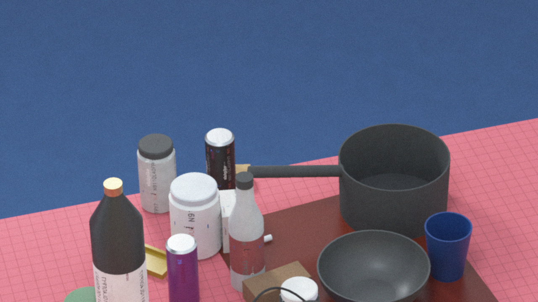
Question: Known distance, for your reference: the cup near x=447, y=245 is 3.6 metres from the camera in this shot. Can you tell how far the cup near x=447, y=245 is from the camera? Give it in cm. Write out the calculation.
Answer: Distance ≈ 360.0 cm (from the question)
No estimate is needed, so the answer is 360.0 cm.
